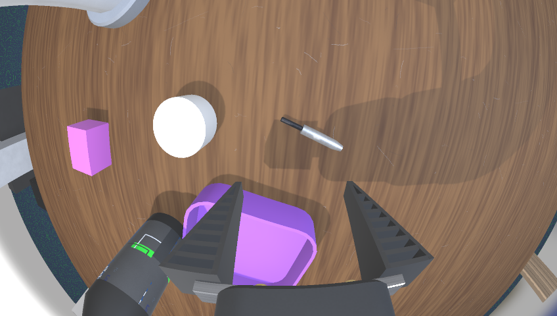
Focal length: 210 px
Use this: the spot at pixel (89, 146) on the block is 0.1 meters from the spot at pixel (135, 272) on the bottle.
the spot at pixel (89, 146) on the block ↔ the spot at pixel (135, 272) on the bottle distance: 0.1 meters
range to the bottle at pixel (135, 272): 0.1 meters
